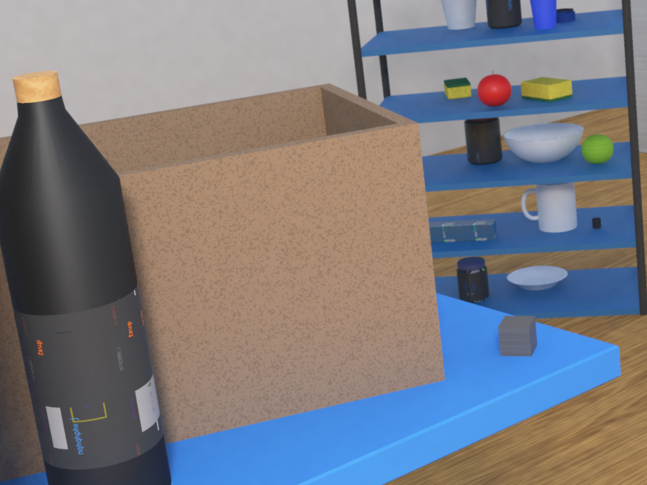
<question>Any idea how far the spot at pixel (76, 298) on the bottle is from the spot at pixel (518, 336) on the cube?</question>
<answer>40.9 cm</answer>
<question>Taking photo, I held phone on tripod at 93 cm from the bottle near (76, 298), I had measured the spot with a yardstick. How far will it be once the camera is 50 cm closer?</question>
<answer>43 cm</answer>
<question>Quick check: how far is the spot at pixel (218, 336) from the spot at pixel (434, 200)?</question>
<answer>327.2 cm</answer>
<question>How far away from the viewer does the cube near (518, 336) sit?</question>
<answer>117.9 cm</answer>
